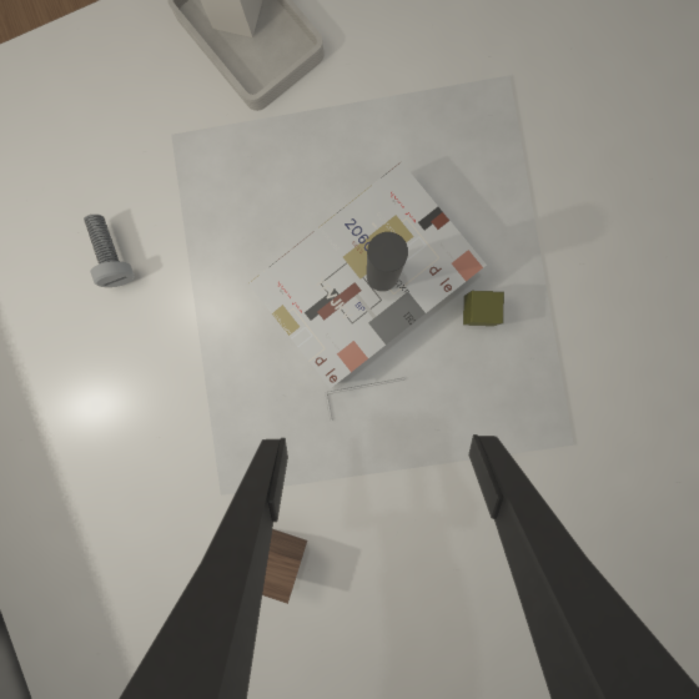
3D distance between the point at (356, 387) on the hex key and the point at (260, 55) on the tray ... 382 mm
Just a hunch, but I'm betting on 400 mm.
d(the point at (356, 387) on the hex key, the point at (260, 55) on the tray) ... 382 mm
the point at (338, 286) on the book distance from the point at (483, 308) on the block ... 143 mm
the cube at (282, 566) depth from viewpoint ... 357 mm
